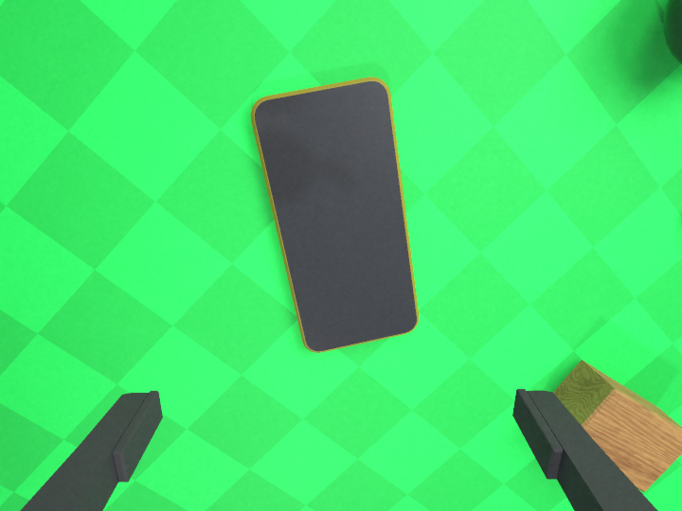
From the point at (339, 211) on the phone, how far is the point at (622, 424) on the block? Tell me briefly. Roughly 8.9 inches in a straight line.
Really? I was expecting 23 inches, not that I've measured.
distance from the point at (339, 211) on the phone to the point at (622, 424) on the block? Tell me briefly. Straight line: 8.9 inches.
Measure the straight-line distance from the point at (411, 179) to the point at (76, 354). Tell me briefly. Close to 8.6 inches.
